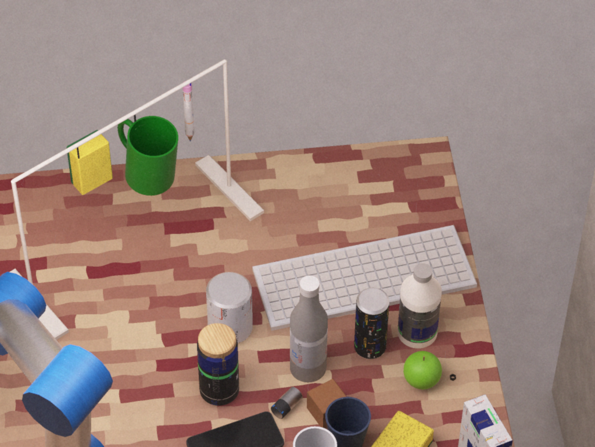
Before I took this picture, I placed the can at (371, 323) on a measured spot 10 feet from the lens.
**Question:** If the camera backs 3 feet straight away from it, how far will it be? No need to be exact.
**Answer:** 13 feet.

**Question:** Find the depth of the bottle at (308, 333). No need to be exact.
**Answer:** Around 10 feet.

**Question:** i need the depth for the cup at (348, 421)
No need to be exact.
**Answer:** Around 10 feet.

